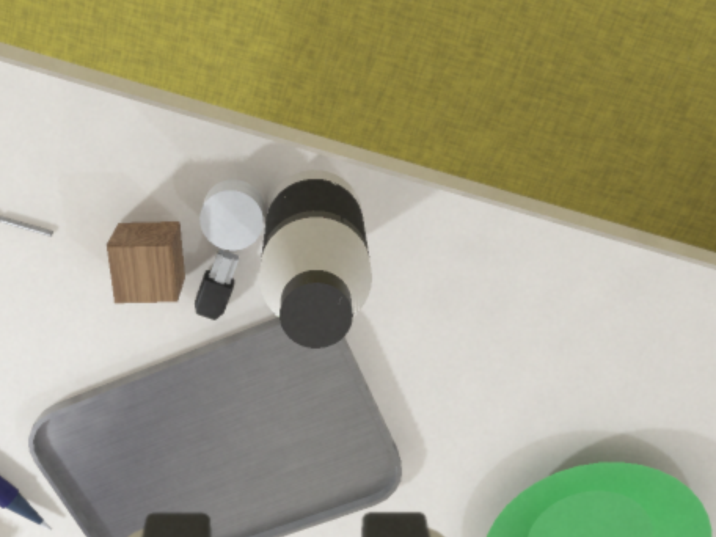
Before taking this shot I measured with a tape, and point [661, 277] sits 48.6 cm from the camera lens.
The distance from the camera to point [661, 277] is 48.6 cm.
